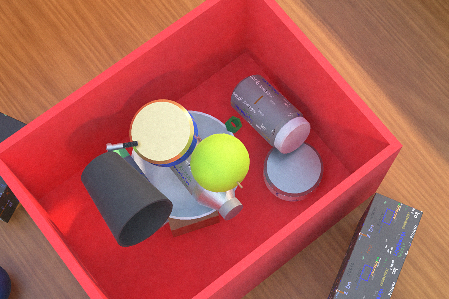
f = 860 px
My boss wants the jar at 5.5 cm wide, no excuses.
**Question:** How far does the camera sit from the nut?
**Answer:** approximately 117.9 cm

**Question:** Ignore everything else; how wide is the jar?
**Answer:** approximately 6.1 cm

